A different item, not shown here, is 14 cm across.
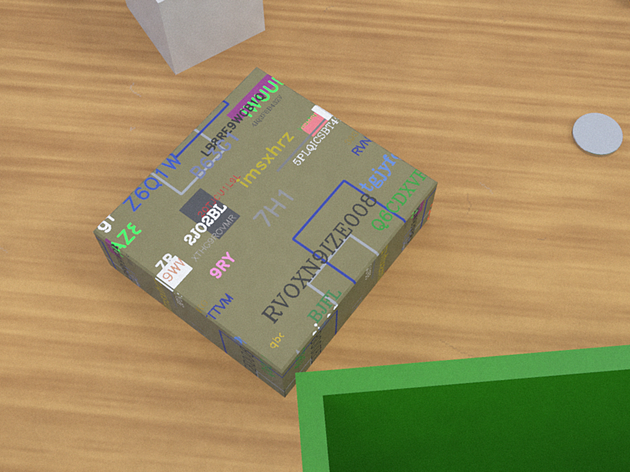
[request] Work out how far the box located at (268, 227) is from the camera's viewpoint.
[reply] around 28.1 cm
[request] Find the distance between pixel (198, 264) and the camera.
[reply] around 27.5 cm
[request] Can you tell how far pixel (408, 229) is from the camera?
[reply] around 29.3 cm
